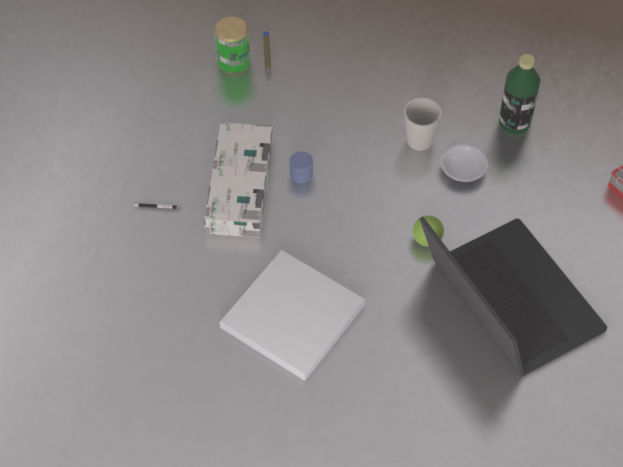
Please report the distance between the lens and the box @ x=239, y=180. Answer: about 259 cm
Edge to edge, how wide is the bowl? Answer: about 9 cm
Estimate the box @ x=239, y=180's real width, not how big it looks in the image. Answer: about 11 cm
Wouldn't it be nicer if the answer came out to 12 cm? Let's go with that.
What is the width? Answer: about 11 cm
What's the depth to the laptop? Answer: about 248 cm
